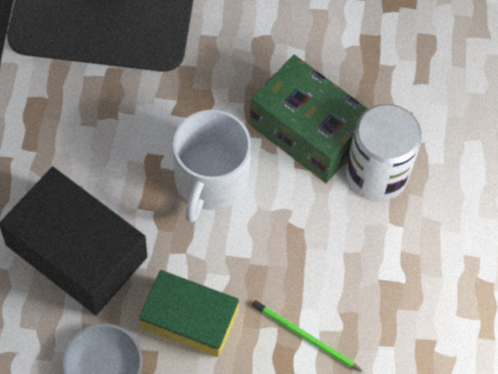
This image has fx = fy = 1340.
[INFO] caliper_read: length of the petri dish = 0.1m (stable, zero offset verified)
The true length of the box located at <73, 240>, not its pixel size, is 0.15m.
